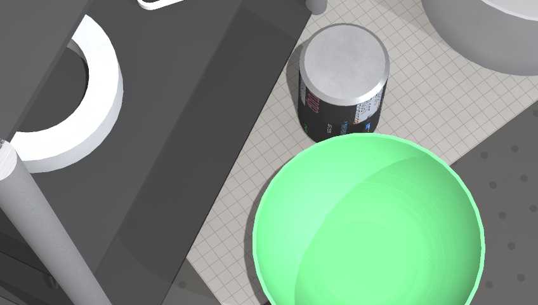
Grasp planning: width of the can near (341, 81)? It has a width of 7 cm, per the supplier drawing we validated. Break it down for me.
Actual span ~ 7.0 cm (given)
Answer: 7.0 cm
